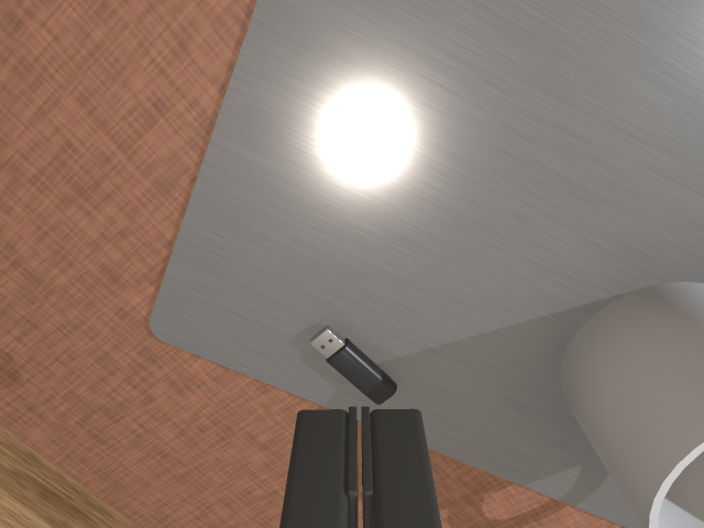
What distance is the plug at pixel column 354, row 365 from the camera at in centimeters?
20.8 cm

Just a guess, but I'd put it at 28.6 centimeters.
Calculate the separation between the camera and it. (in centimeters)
20.8 cm

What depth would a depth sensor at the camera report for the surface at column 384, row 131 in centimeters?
17.5 cm

